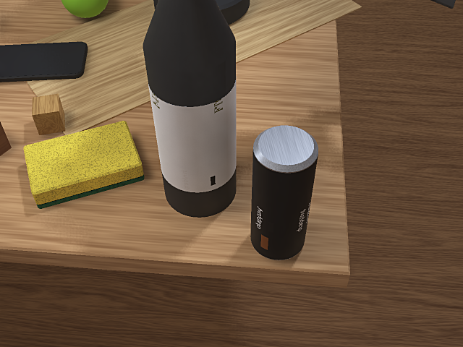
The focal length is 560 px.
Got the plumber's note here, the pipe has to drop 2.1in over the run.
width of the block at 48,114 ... 1.3in.
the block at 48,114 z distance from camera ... 24.9in.
